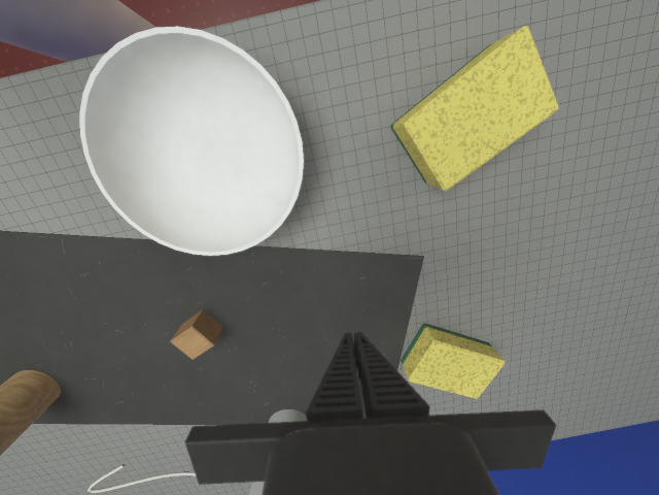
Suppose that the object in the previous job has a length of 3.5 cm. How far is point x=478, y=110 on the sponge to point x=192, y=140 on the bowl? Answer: around 21.8 cm
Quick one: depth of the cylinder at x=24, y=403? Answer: around 27.3 cm
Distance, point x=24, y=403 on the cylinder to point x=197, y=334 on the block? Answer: around 19.8 cm
